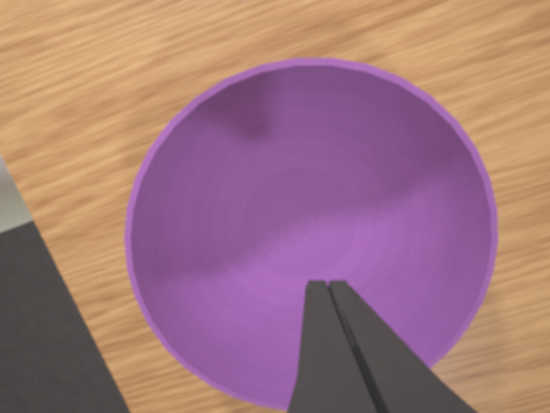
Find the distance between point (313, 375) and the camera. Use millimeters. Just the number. 70
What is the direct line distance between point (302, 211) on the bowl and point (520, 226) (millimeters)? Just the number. 137
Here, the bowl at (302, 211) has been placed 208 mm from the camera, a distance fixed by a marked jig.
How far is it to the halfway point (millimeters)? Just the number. 104
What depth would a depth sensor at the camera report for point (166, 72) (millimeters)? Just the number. 193
